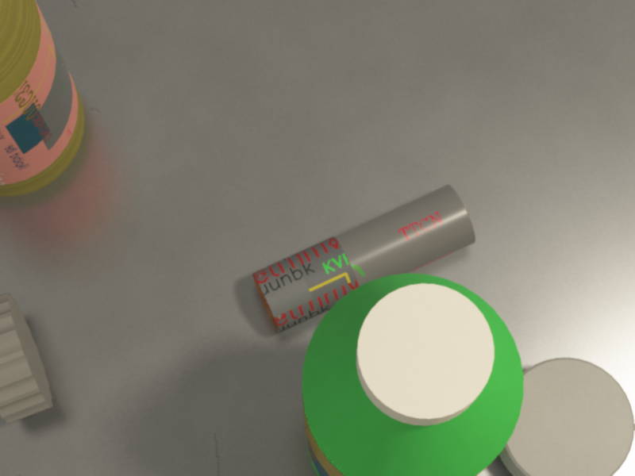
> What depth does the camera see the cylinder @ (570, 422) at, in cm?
Roughly 47.4 cm.
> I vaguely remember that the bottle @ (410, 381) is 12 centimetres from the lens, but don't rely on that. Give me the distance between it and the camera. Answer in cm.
Roughly 33.7 cm.
